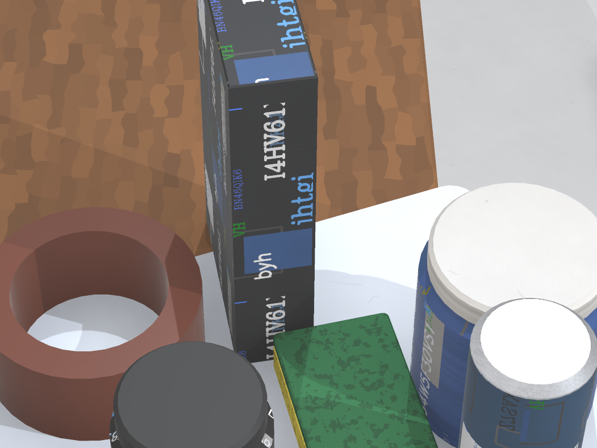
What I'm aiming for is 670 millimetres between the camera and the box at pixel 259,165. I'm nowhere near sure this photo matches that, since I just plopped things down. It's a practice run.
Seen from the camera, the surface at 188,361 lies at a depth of 777 millimetres.
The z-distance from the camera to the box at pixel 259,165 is 823 millimetres.
